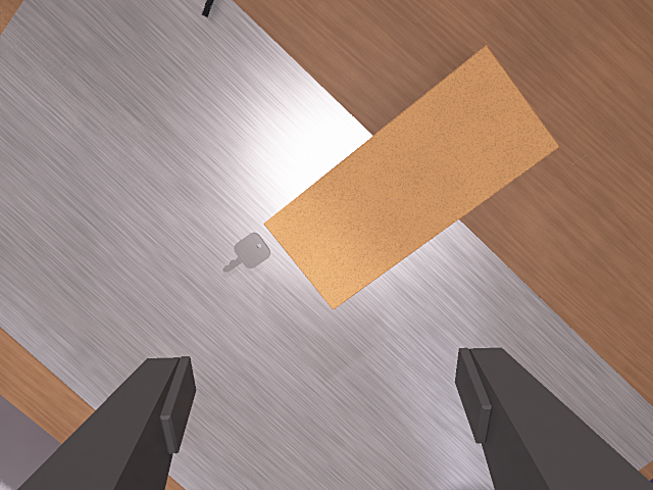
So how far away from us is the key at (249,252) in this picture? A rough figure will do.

~0.43 m

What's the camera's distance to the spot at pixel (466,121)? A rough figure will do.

~0.35 m

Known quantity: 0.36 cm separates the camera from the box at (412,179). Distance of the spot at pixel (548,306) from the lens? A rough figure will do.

~0.42 m

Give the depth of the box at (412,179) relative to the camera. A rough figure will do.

About 0.36 m, going by the photo. Is 0.36 cm a typo?

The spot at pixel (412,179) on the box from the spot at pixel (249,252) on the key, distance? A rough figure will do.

~0.15 m

